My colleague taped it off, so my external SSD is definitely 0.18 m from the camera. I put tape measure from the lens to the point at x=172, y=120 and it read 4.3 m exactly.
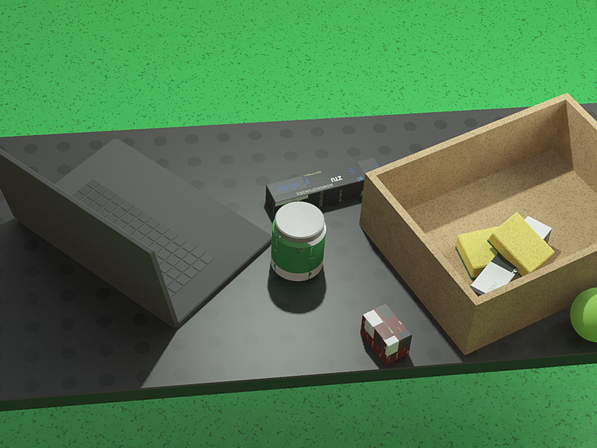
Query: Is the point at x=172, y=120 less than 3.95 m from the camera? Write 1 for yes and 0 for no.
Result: 0
